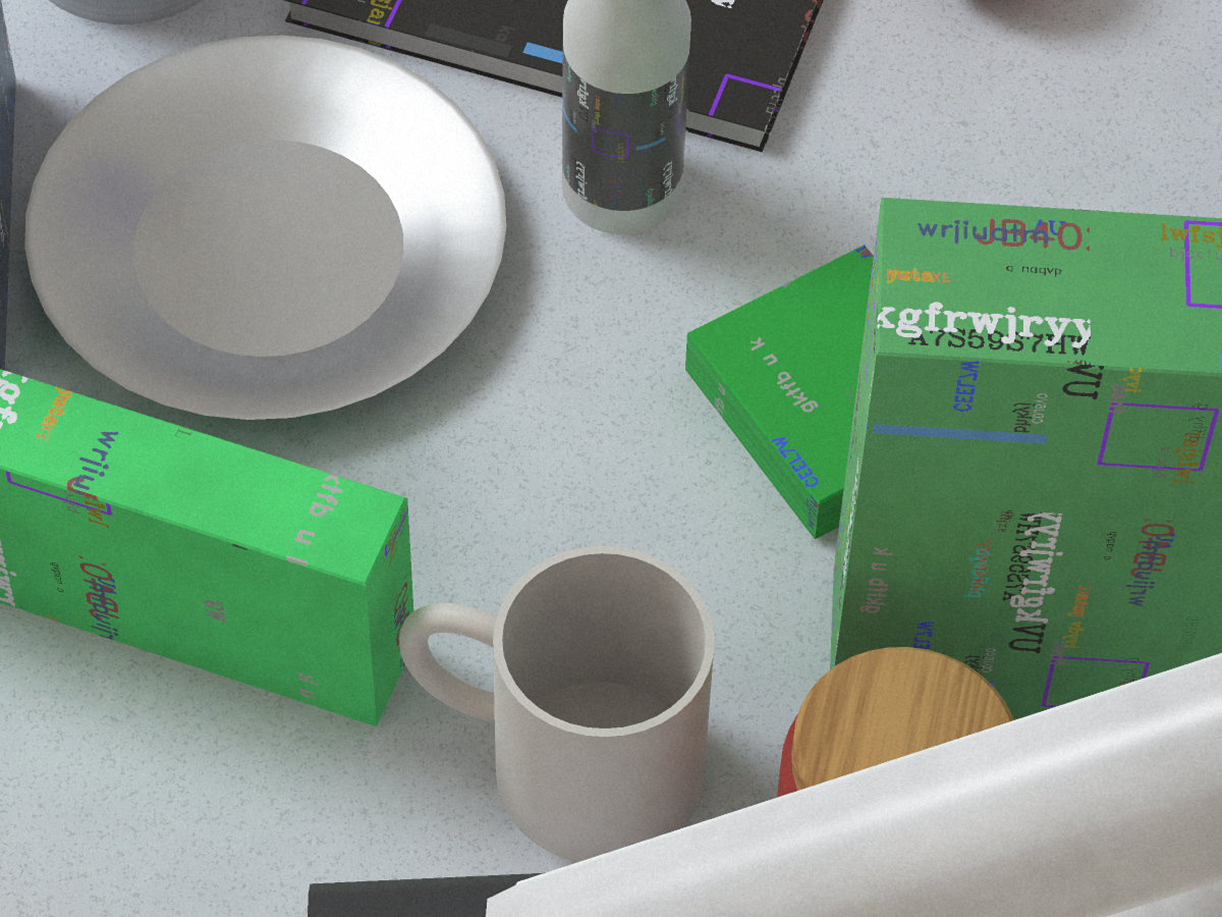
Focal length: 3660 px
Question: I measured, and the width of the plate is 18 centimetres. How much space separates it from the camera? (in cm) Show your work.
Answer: Real size ~ 18.0 cm, as given
Opposite edges: (25, 227), (505, 227)
Size in pixels = 505 - 25 = 480 px
Distance = focal length * real size / size in pixels = 3660 * 18.0 / 480 = 137.2 cm
